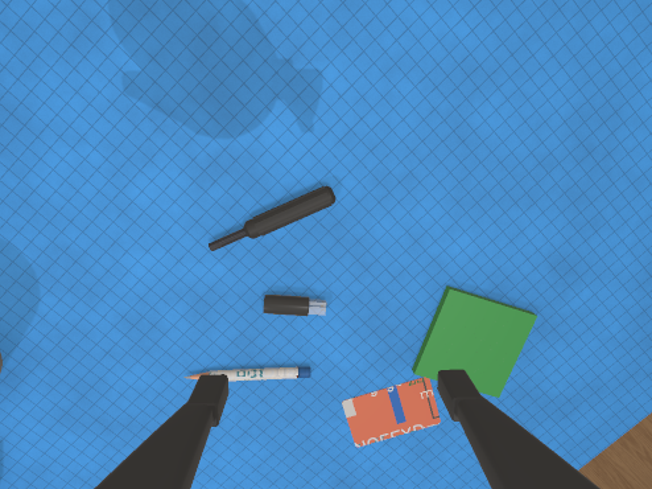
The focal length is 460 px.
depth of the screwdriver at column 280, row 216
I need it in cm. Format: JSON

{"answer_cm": 36.9}

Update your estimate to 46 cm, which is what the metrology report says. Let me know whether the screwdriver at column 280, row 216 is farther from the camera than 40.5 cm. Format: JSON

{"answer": true}

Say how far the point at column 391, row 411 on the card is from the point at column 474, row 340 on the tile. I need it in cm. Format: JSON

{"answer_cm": 13.1}

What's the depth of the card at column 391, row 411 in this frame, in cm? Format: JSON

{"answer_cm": 54.9}

